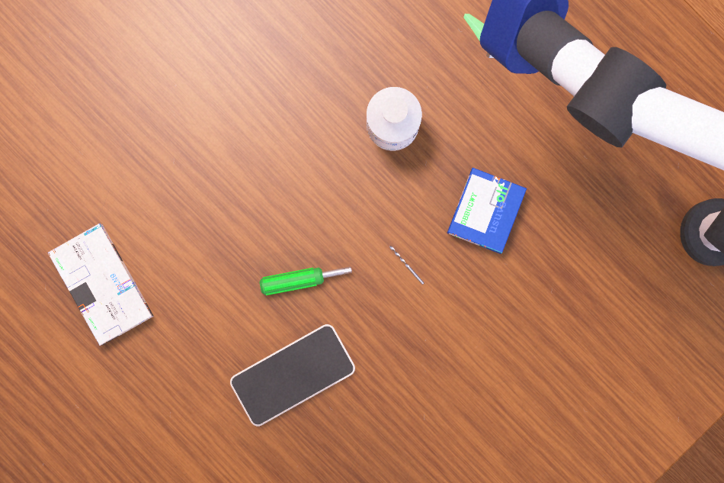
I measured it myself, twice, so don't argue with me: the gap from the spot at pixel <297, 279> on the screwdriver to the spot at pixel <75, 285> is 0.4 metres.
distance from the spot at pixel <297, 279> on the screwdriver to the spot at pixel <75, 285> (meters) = 0.4
